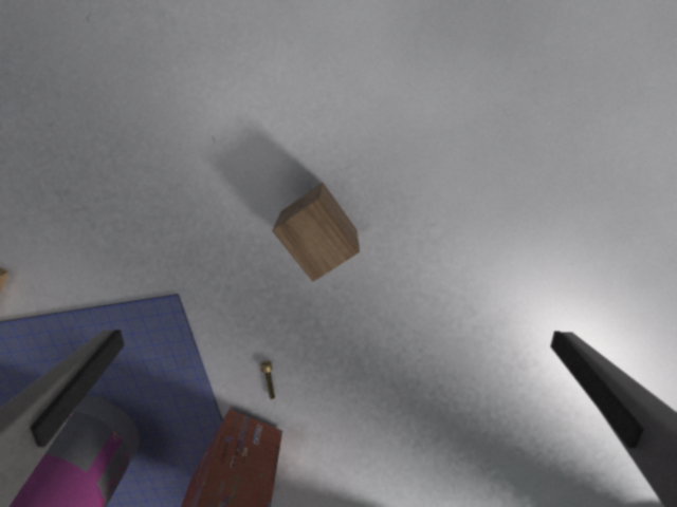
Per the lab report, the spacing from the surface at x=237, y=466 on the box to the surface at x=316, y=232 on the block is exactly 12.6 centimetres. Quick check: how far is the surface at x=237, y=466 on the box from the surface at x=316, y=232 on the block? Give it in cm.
12.6
